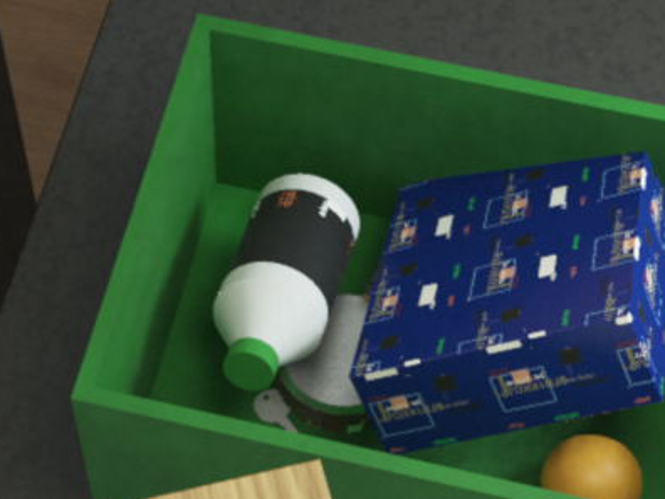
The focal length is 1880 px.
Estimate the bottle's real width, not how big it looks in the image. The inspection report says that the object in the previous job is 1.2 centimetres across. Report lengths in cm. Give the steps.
Depth ≈ 111.1 cm
Edge pixels: (230, 263), (331, 303)
Apparent span = √((331 - 230)² + (303 - 263)²) = 109 px
True span = depth × apparent span / focal length = 111.1 × 109 / 1880 = 6.4 cm
